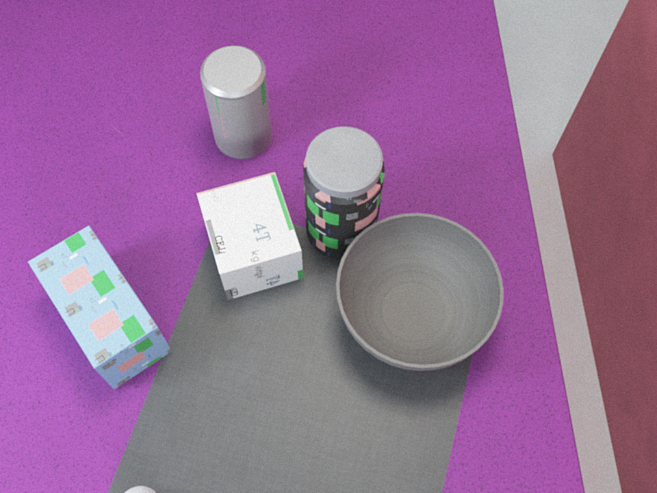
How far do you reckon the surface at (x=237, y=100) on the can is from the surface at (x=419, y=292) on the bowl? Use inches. roughly 10.6 inches
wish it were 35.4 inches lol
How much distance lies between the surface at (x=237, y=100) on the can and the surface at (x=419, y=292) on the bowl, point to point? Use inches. roughly 10.6 inches
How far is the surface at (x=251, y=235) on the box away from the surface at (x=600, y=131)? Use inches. roughly 32.4 inches
